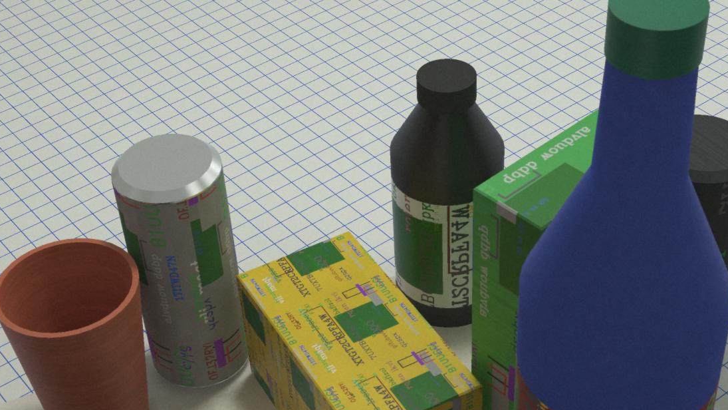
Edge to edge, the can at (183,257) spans 1.9 inches.
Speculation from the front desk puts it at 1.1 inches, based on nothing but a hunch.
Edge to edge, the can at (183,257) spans 1.9 inches.
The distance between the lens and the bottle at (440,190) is 25.6 inches.
